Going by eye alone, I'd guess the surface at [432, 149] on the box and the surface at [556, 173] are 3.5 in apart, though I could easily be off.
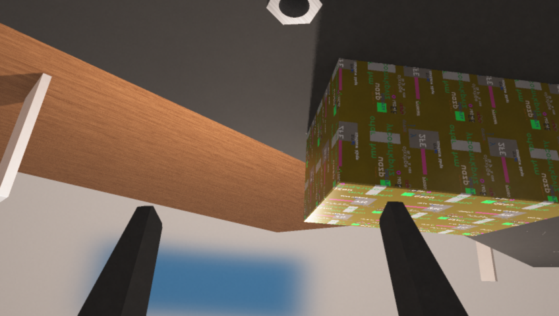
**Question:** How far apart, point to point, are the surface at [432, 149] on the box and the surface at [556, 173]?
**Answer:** 3.2 in.

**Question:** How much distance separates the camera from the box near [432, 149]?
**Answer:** 8.6 in.

